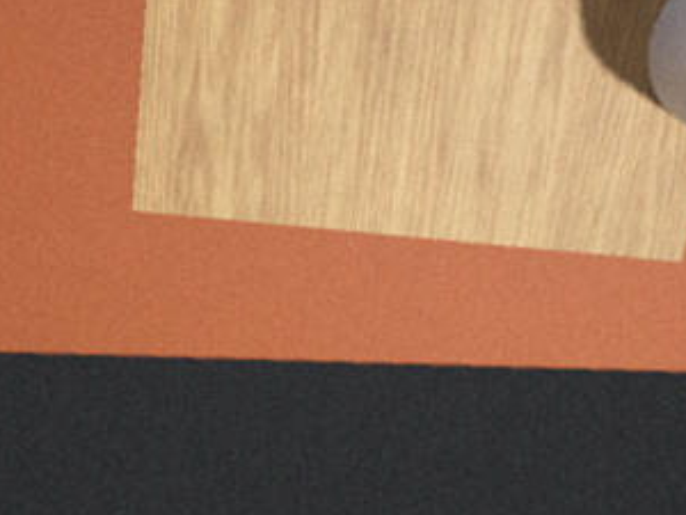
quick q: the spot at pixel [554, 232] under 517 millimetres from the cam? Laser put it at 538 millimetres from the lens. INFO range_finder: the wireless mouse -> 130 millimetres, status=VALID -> No.
